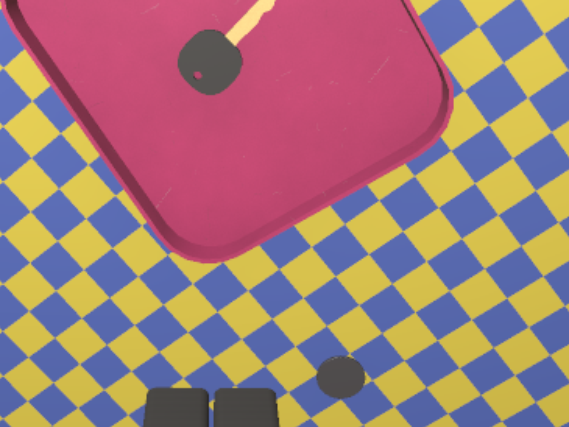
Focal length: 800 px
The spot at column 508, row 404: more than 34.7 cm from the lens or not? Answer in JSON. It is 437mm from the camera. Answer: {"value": true}
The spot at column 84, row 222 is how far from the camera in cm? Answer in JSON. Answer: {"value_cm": 40.1}
